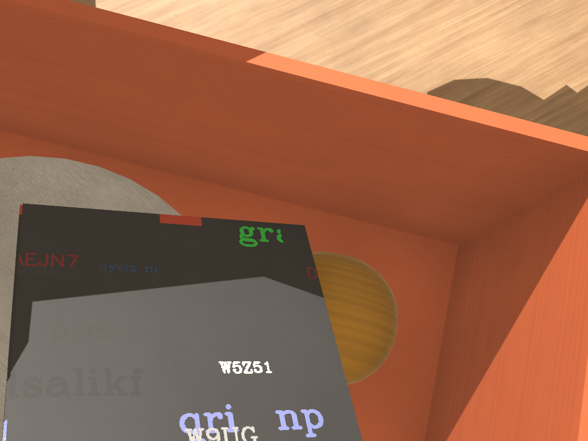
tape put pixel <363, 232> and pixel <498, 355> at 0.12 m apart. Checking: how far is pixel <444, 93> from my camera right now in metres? 0.43 m
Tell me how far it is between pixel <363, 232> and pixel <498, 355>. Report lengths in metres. 0.12 m
